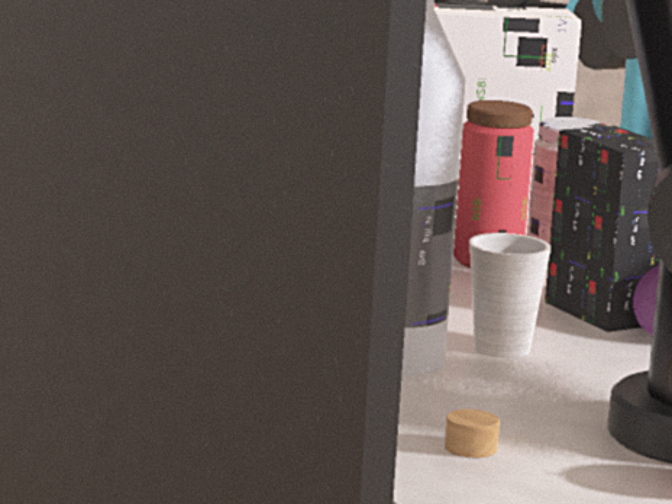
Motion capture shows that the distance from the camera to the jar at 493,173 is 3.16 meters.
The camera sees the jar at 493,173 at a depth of 3.16 meters.
